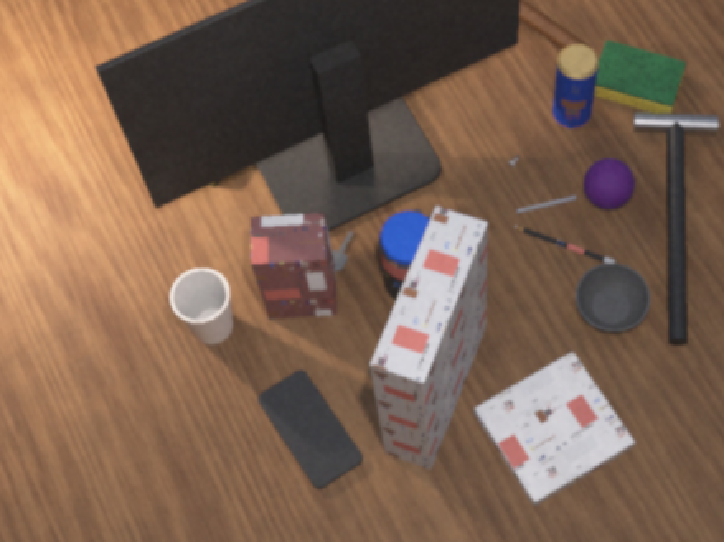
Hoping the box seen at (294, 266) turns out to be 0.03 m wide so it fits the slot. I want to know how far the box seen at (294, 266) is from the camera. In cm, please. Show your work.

True span ≈ 9.5 cm
Edge pixels: (253, 268), (334, 263)
Apparent span = √((334 − 253)² + (268 − 263)²) = 81 px
Focal length ≈ 1460 px
Depth = focal length × true span ÷ apparent span = 1460 × 9.5 ÷ 81 = 171.2 cm
